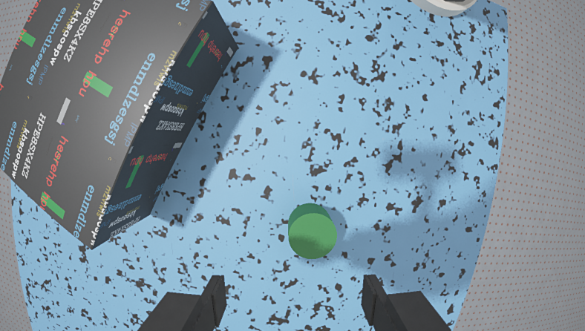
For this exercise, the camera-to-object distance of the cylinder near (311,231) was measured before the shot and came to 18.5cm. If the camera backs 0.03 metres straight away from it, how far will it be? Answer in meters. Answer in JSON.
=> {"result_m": 0.215}
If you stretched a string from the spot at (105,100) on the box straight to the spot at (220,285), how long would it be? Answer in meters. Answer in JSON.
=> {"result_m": 0.101}
